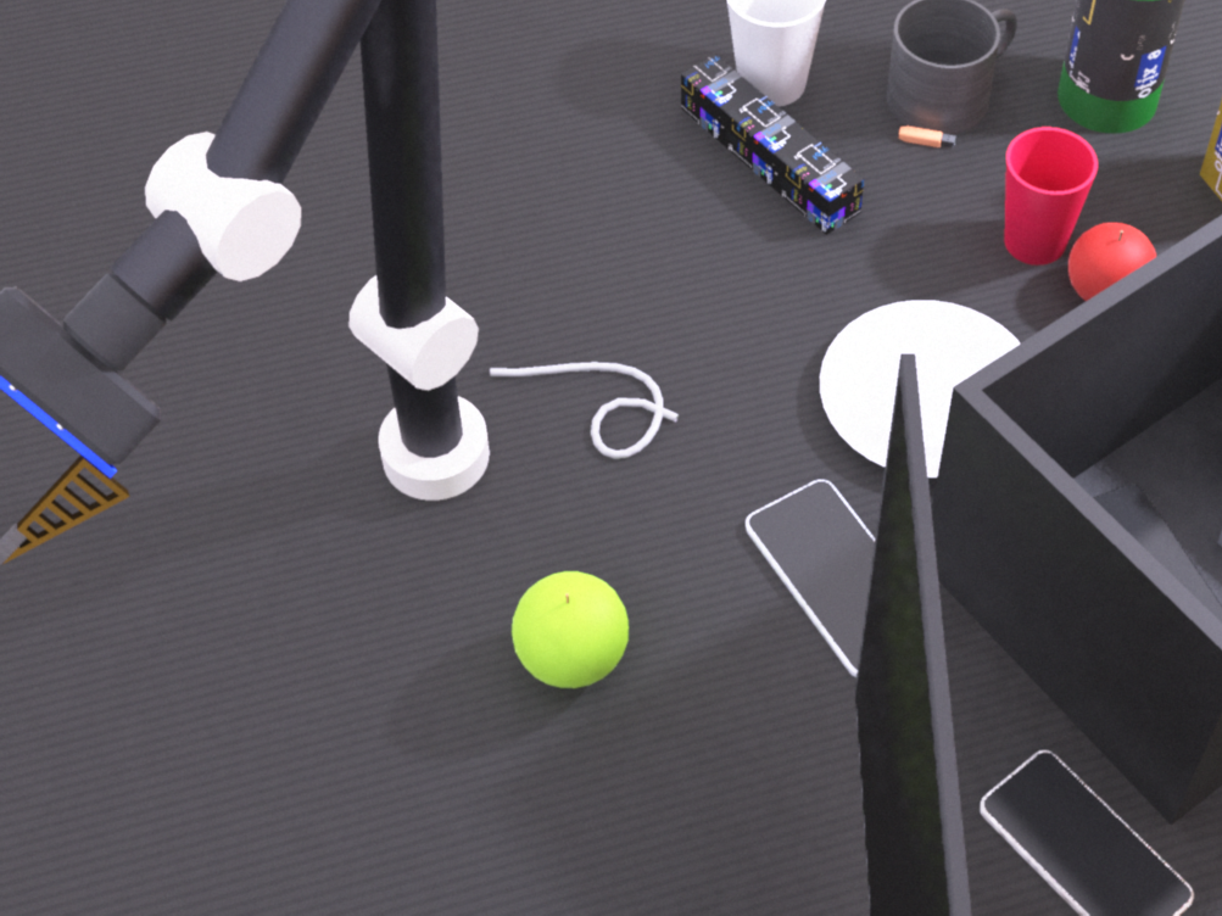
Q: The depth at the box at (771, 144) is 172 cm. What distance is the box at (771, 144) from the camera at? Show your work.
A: Depth = 172.0 cm (as stated)
So the depth is 172.0 cm.
